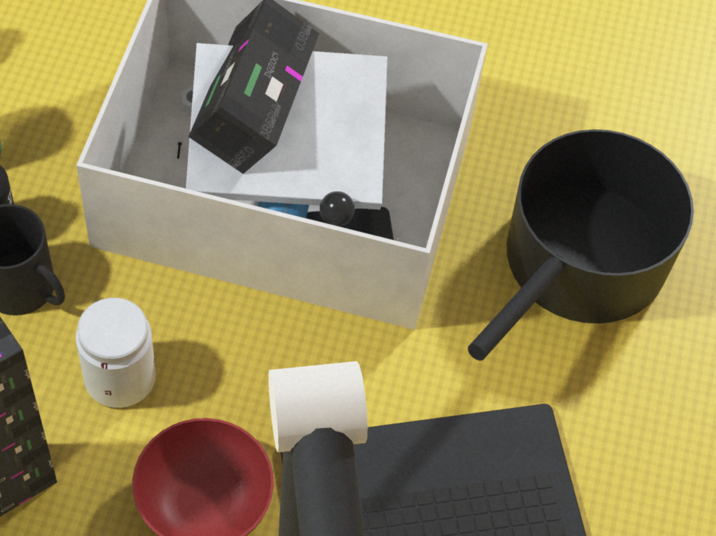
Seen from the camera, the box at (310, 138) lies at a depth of 1.81 m.
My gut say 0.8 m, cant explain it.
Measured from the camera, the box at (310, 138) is 1.81 m away.
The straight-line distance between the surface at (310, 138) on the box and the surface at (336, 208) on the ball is 0.1 m.
